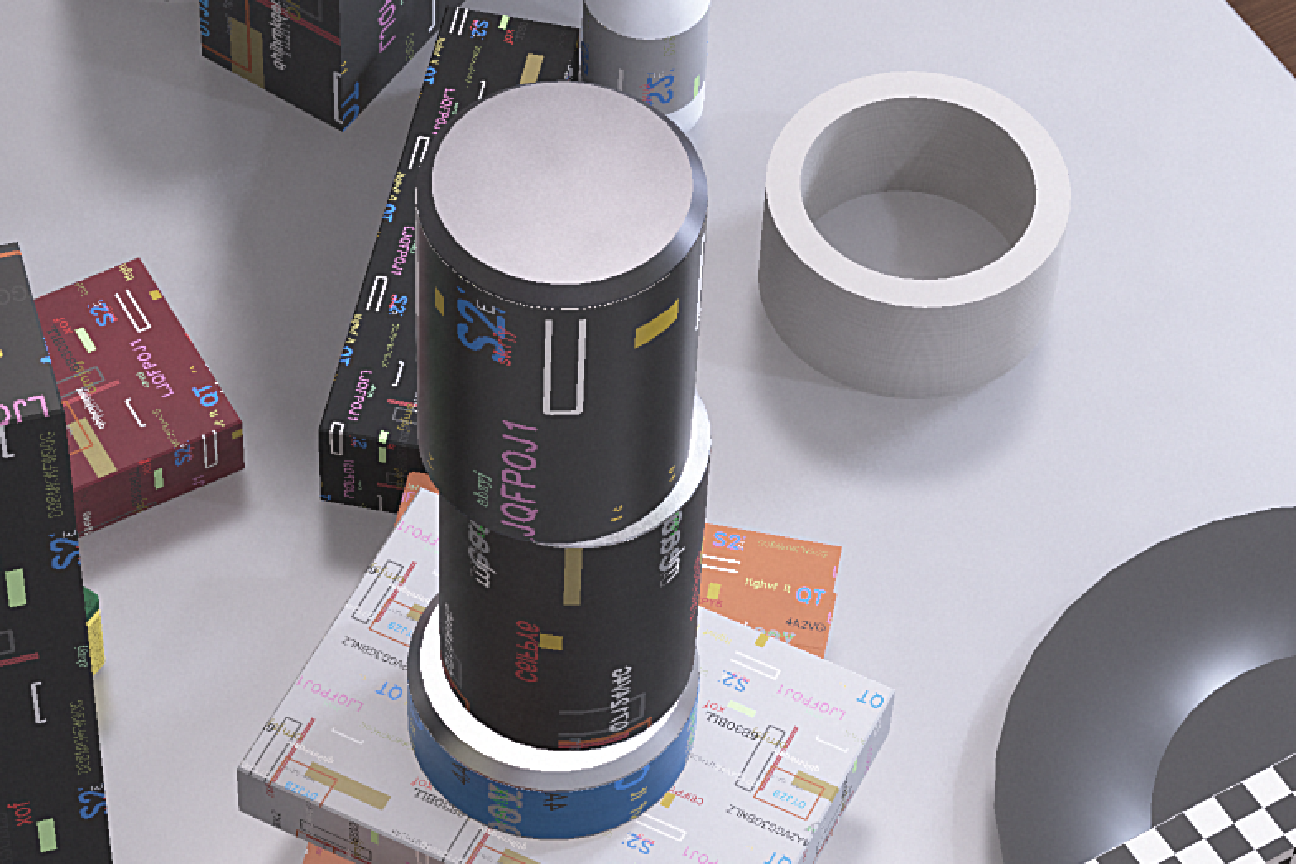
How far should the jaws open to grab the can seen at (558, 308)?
My estimate is 0.07m.

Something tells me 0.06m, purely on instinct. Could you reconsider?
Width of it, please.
Approximately 0.07m.

